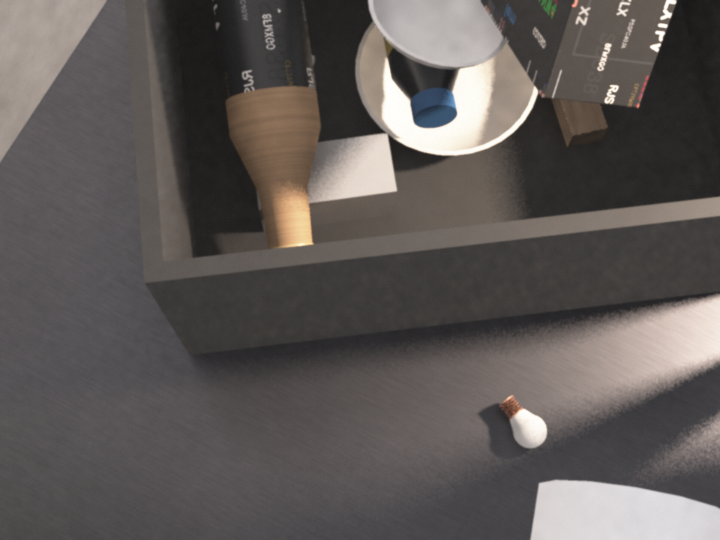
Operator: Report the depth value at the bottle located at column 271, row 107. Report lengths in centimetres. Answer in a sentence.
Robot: The depth of the bottle located at column 271, row 107 is 71.6cm.
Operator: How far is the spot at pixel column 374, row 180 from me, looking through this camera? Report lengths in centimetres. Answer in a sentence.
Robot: The camera sees the spot at pixel column 374, row 180 at a depth of 76.3cm.
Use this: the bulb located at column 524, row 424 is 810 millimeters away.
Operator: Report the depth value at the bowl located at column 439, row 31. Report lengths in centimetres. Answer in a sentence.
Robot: The camera depth at the bowl located at column 439, row 31 is 81.1cm.
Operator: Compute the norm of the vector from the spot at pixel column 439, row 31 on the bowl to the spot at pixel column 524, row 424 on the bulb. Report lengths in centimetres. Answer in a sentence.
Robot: A string stretched from the spot at pixel column 439, row 31 on the bowl to the spot at pixel column 524, row 424 on the bulb would measure 28.8cm.
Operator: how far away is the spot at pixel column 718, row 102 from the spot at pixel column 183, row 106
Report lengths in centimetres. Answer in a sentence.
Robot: The 3D distance between the spot at pixel column 183, row 106 and the spot at pixel column 718, row 102 comes to 41.8cm.
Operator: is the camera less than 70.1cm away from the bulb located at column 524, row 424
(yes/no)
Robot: No.
